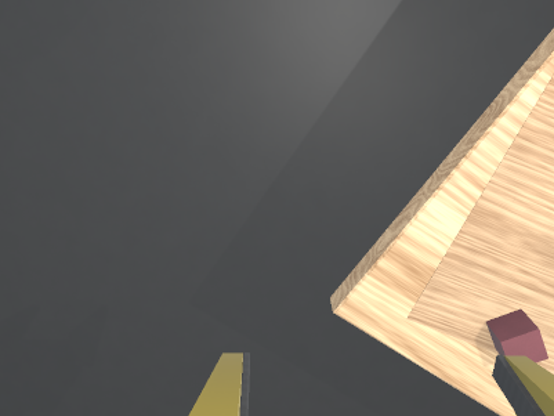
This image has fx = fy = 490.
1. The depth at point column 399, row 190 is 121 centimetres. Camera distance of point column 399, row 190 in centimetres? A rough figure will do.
121
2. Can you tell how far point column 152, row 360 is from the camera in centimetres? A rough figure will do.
137
